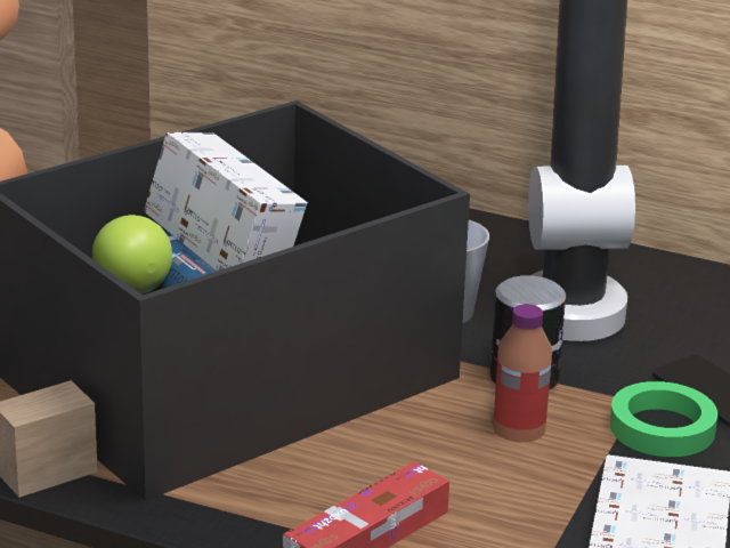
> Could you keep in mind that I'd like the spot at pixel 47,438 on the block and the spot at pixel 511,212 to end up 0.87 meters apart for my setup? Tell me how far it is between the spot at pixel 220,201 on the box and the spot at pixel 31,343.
approximately 0.24 meters
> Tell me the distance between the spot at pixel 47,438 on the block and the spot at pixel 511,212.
approximately 0.8 meters
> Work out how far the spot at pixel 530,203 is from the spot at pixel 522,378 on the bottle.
approximately 0.3 meters
